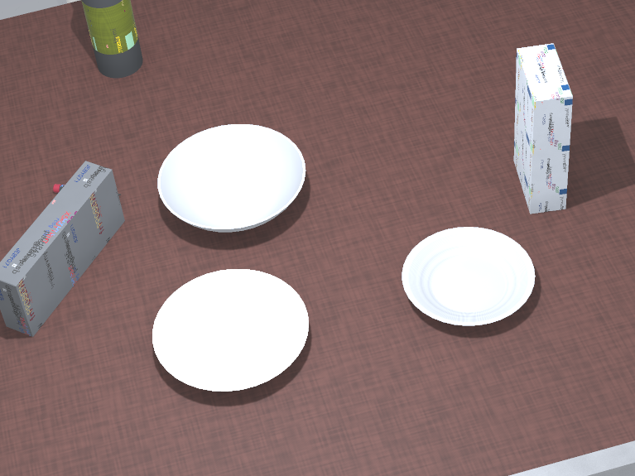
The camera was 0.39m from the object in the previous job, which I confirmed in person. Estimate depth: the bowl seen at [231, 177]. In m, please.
Roughly 1.76m

